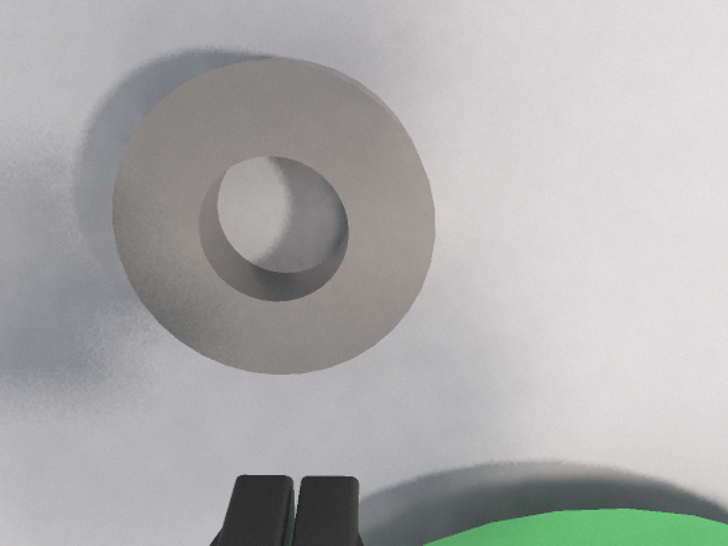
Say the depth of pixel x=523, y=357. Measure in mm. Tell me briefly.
Close to 169 millimetres.

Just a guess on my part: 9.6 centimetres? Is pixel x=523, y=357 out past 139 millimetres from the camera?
Yes

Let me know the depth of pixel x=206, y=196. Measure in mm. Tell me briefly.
About 138 millimetres.

